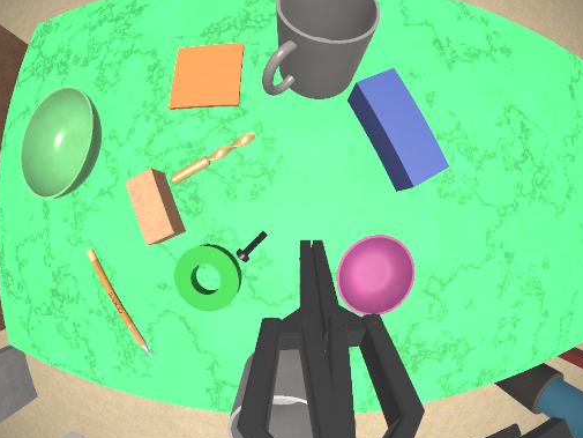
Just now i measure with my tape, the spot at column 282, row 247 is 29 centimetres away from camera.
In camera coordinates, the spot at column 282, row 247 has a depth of 29 centimetres.
